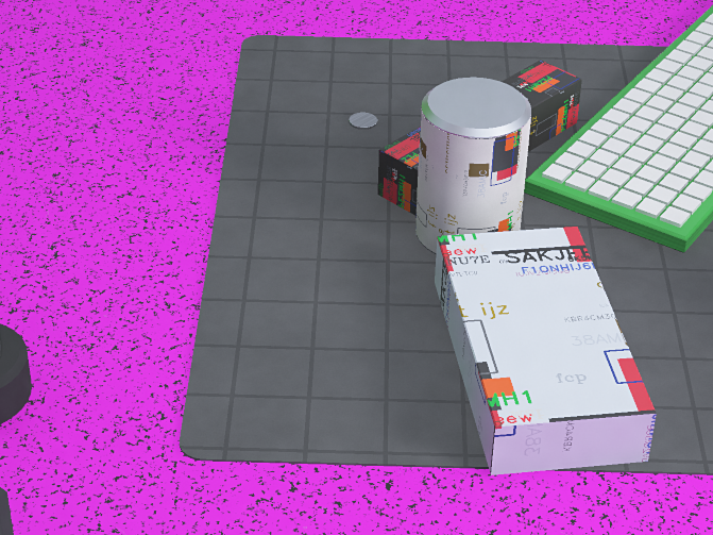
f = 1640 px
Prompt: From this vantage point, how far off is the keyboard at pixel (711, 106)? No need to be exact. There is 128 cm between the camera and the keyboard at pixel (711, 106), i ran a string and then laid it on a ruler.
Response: No need to estimate: it's 128 cm.

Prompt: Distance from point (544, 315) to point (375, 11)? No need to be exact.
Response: It comes to 49 cm.

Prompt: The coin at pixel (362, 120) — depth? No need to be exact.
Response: The camera is 128 cm from the coin at pixel (362, 120).

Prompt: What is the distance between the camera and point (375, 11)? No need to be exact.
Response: The camera is 143 cm from point (375, 11).

